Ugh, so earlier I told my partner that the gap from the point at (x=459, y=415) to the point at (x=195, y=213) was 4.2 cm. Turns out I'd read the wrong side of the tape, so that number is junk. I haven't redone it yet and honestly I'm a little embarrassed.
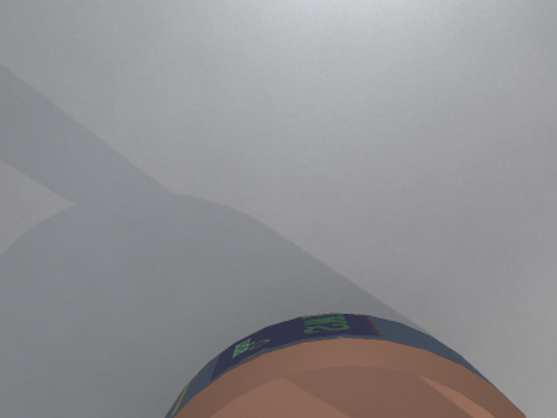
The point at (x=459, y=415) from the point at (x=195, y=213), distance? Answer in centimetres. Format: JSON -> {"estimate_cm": 7}
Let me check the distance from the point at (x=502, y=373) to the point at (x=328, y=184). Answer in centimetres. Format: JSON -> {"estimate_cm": 5.7}
